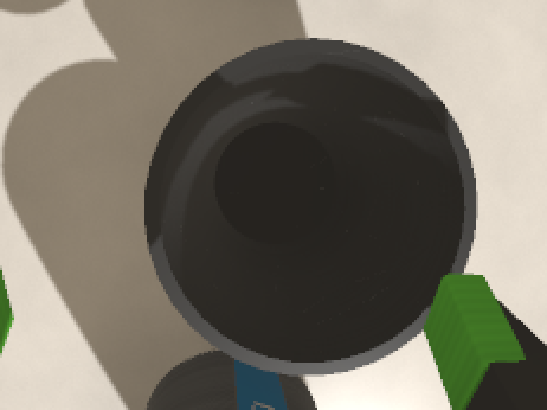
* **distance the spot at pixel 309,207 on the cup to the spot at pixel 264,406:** 71 mm
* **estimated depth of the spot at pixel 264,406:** 152 mm
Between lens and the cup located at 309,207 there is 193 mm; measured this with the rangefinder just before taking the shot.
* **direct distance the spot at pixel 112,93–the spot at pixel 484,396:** 153 mm
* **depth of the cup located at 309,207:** 193 mm
